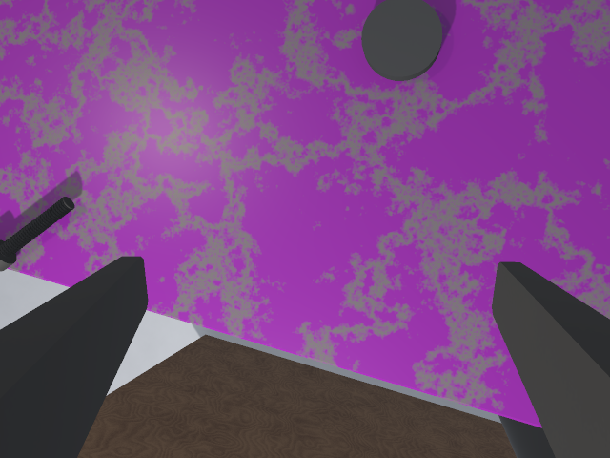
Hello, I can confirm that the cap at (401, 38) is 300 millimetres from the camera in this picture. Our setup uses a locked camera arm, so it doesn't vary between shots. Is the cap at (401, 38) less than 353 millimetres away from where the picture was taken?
yes
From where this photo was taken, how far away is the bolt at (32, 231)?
340 millimetres
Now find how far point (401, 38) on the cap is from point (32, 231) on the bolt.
239 millimetres
